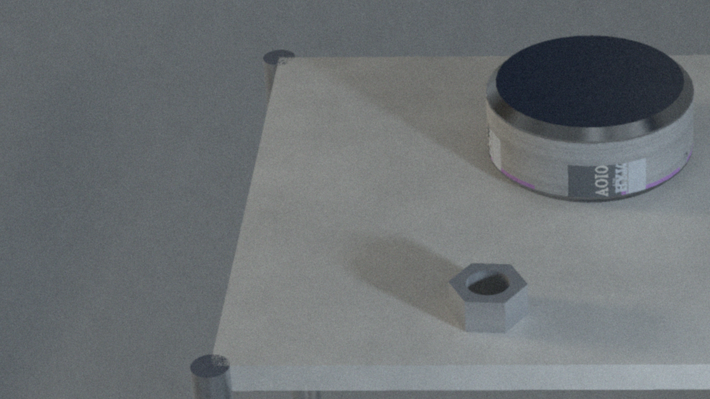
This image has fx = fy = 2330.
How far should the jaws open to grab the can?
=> 0.083 metres
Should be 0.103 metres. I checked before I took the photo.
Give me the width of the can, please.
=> 0.103 metres
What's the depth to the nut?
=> 1.06 metres
